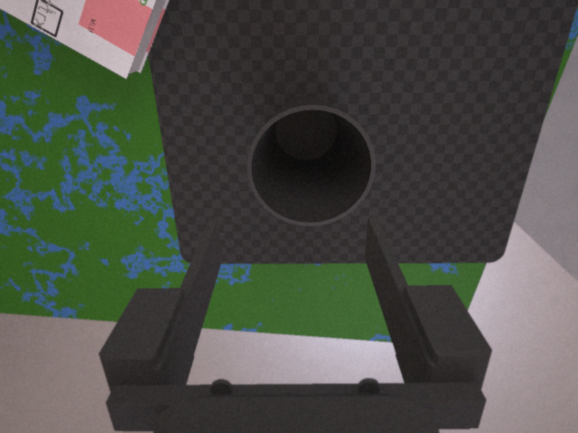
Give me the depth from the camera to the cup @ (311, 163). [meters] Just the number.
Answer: 0.364
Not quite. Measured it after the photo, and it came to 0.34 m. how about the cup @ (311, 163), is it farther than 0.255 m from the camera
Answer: Yes
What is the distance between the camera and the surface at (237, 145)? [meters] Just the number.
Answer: 0.344
